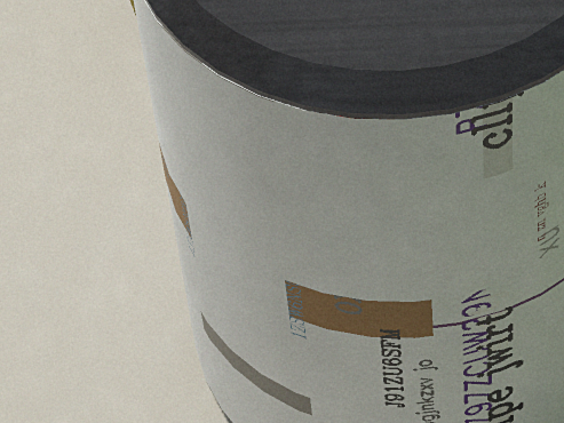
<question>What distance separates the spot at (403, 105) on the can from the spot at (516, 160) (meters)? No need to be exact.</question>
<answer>0.02</answer>
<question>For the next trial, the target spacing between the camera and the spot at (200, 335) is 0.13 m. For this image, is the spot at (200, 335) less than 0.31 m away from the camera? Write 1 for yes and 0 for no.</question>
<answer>0</answer>
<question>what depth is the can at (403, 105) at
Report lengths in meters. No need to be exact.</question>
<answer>0.35</answer>
